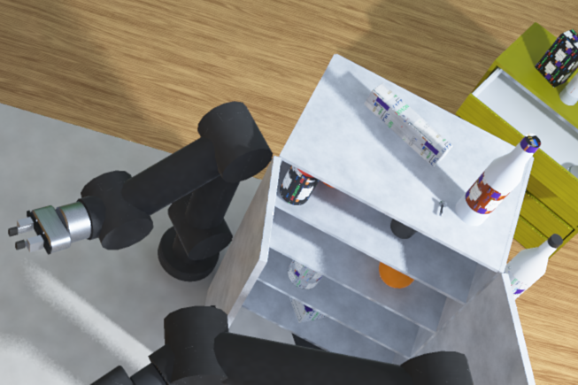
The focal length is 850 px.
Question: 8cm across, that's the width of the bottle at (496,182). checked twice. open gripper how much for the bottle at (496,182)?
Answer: From what you told me, 8cm.

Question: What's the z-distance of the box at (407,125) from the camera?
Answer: Depth: 226cm.

